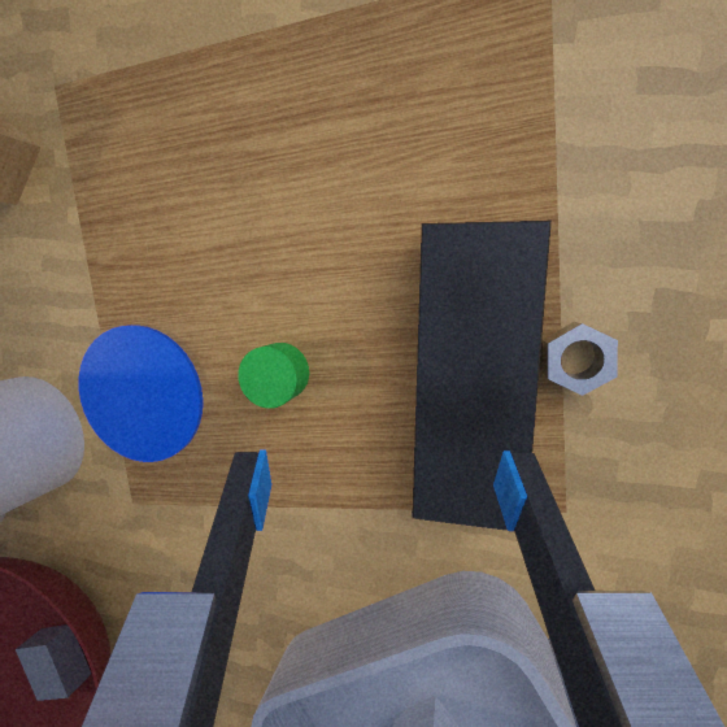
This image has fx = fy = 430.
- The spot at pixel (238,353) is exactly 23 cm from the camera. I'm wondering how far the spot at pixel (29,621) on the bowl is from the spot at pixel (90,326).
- 21.8 cm
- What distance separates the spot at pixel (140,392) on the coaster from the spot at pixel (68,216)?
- I get 10.7 cm.
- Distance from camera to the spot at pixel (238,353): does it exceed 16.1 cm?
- Yes.
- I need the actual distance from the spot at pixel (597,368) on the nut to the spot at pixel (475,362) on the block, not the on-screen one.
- Straight line: 5.8 cm.
